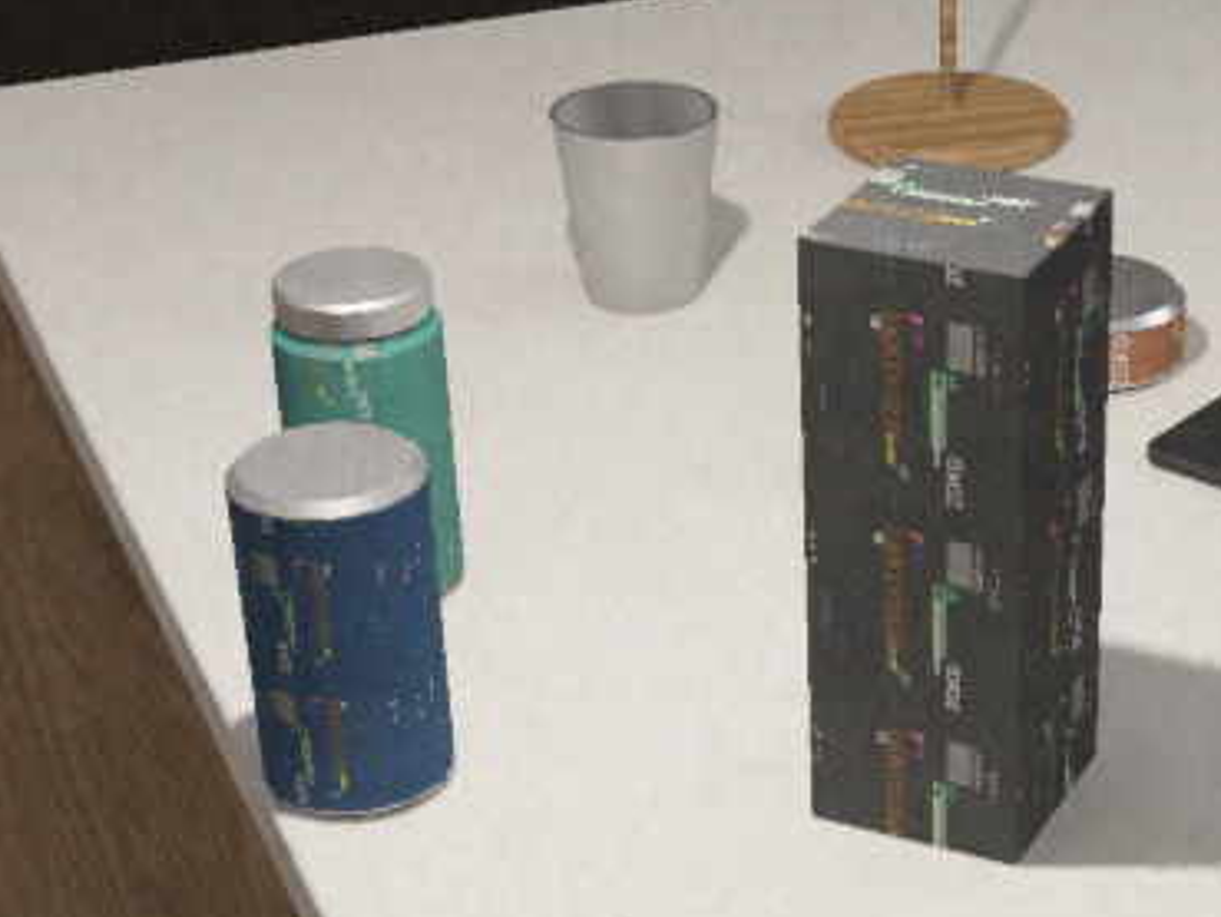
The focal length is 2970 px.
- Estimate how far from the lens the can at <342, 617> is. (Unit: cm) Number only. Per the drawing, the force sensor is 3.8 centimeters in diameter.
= 97.1
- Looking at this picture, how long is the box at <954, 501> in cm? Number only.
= 22.6
